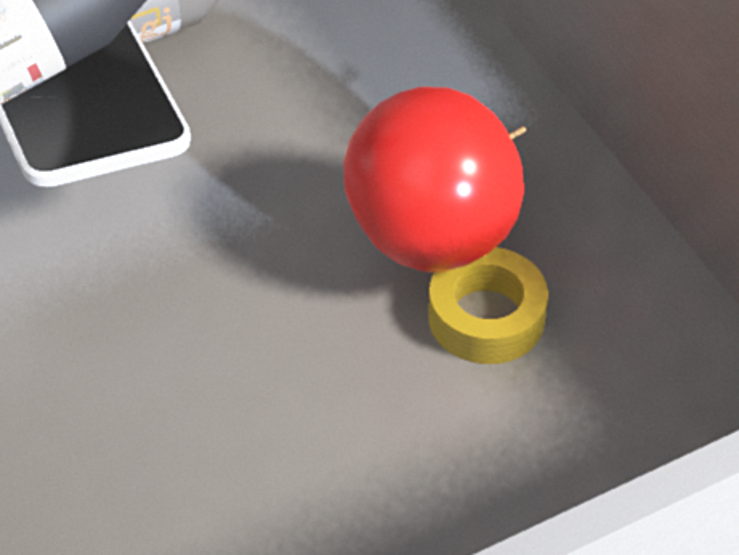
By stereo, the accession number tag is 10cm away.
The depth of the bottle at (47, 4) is 86cm.
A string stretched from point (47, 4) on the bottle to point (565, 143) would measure 27cm.
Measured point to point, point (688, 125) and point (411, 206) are 14cm apart.
